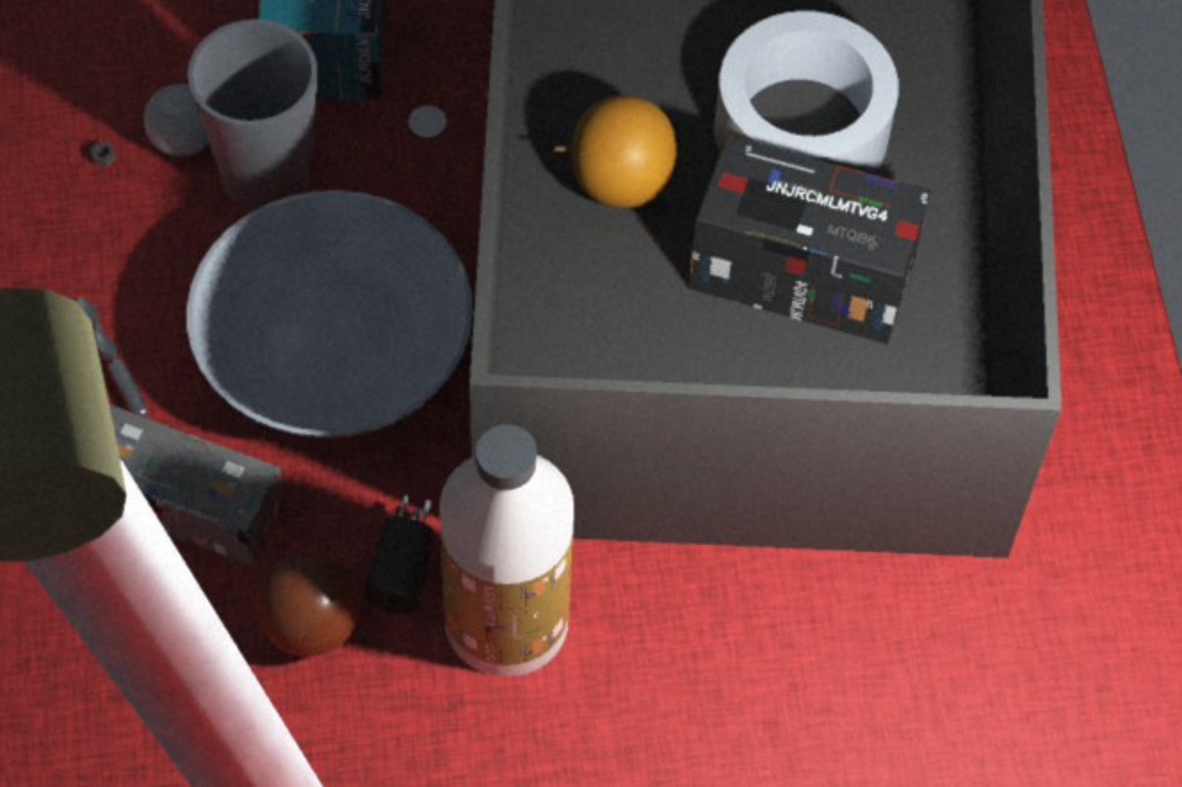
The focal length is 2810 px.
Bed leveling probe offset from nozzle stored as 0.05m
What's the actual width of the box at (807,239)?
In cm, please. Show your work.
Distance ≈ 157.8 cm
Opposite edges: (700, 210), (910, 267)
Apparent span = √((910 − 700)² + (267 − 210)²) = 218 px
Actual span = distance × apparent span / focal length = 157.8 × 218 / 2810 = 12.2 cm
